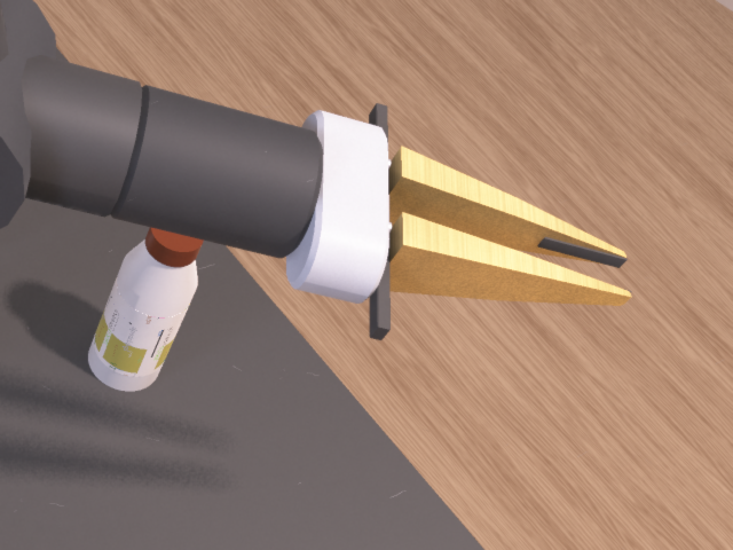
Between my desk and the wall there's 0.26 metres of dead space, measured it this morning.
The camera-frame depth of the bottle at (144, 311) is 0.804 metres.
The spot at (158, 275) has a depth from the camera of 0.791 metres.
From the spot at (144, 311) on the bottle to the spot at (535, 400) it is 1.22 metres.
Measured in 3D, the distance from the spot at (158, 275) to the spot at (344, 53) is 1.557 metres.
